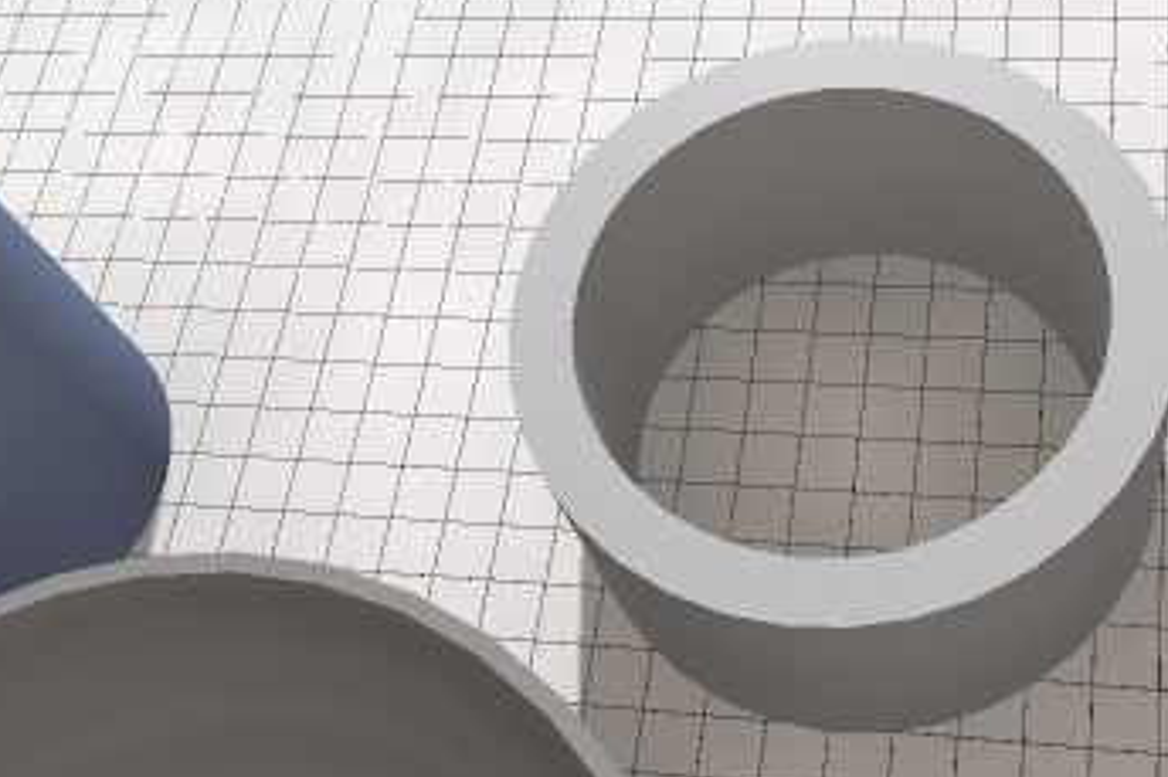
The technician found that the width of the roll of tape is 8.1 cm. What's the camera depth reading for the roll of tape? Depth: 25.2 cm.
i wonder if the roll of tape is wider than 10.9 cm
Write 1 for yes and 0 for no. 0
